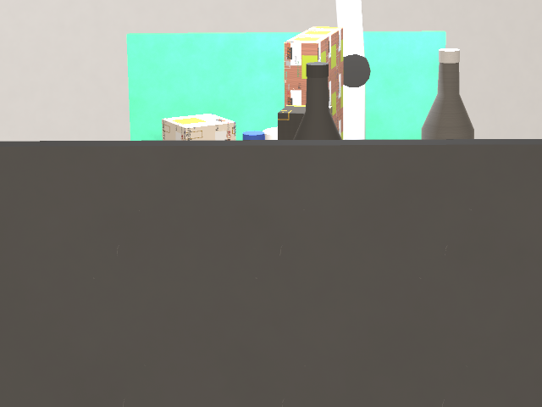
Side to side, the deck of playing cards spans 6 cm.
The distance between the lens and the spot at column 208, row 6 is 561 cm.
